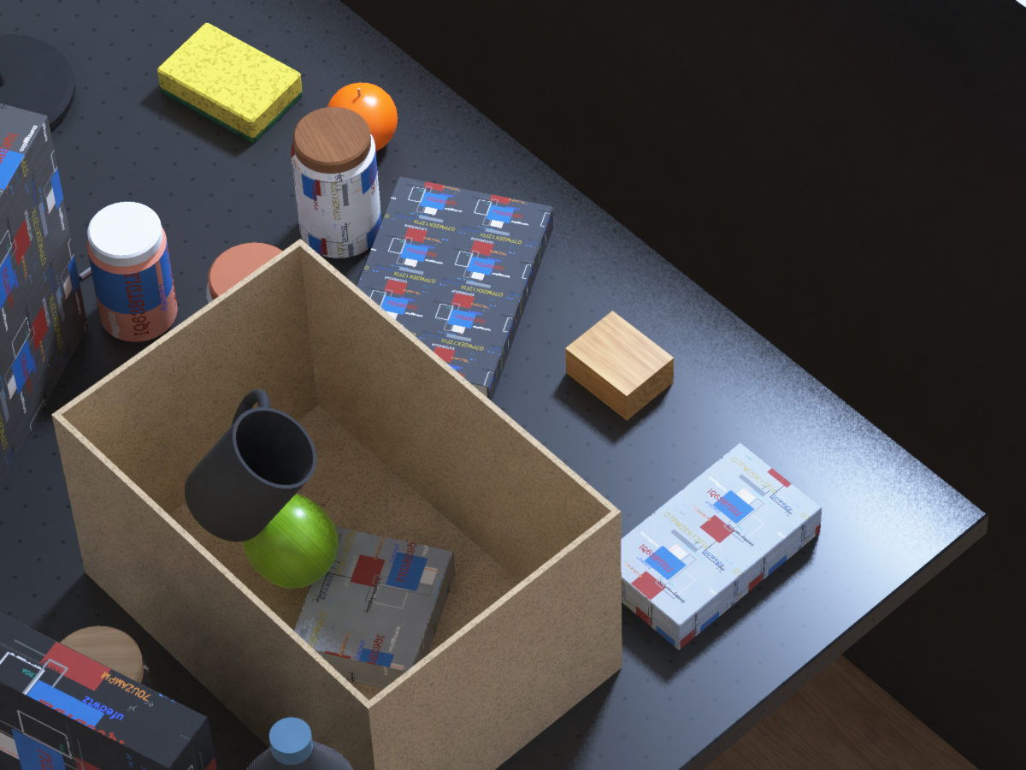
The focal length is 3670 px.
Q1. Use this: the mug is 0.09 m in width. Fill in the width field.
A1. 0.09 m

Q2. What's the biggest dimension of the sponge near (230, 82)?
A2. 0.15 m.

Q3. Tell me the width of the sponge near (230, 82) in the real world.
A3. 0.1 m wide.

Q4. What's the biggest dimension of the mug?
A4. 0.14 m.

